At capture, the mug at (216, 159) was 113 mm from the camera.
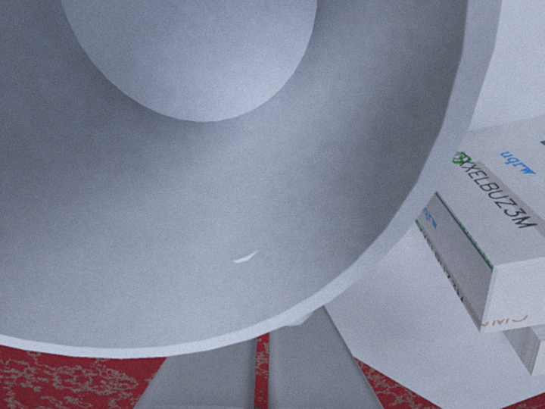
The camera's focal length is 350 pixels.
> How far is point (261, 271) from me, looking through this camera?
around 65 mm
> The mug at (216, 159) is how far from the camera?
113 mm
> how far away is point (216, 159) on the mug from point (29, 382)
around 1961 mm
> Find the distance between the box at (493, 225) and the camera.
around 106 mm
